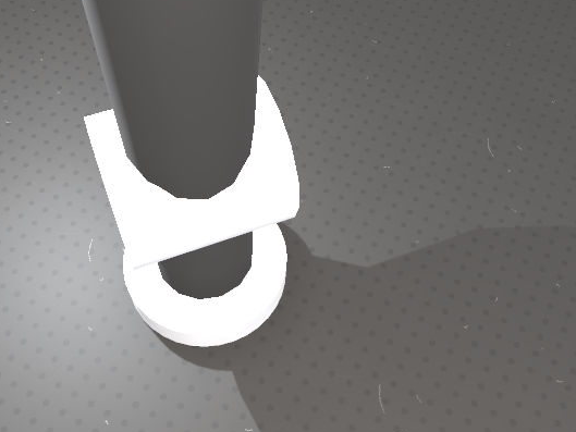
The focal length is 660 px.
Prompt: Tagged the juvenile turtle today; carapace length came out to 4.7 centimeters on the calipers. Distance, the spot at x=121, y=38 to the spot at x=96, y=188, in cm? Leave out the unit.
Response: 37.6

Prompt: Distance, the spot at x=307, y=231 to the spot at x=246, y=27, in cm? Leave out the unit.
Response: 34

